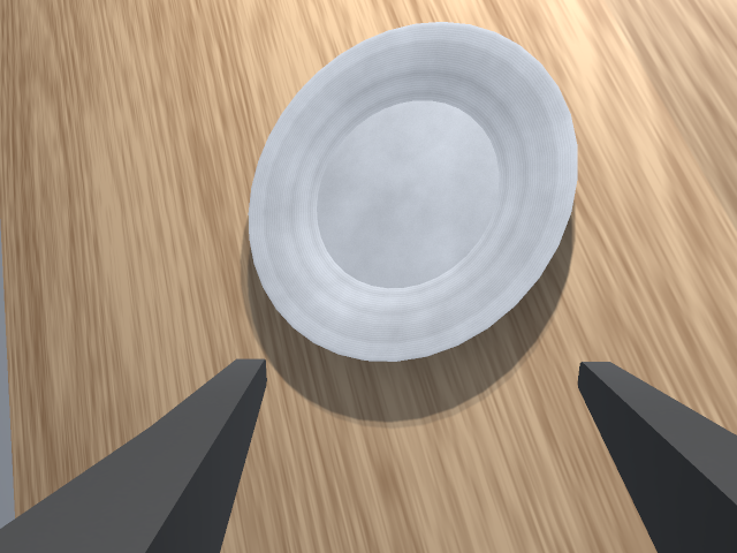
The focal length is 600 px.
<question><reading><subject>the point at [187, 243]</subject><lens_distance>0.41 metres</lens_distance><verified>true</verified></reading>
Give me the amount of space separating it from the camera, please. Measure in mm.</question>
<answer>410 millimeters.</answer>
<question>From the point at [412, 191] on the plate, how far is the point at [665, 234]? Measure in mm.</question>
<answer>About 130 millimeters.</answer>
